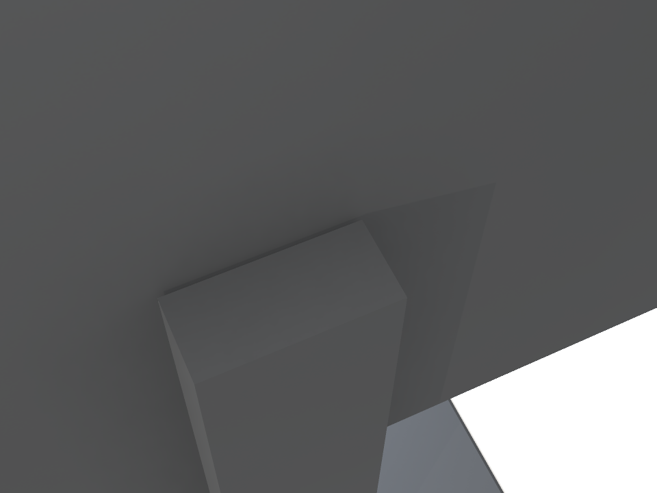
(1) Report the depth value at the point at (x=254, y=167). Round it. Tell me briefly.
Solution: Roughly 9 in from the viewpoint.
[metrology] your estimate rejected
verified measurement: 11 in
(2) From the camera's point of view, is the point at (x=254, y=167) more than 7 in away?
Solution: Yes
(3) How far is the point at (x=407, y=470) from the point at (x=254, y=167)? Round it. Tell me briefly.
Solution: 16 in
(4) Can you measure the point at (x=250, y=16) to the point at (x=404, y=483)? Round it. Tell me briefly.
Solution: Straight line: 18 in.
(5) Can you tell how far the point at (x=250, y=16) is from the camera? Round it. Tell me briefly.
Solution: It's 9 in away.
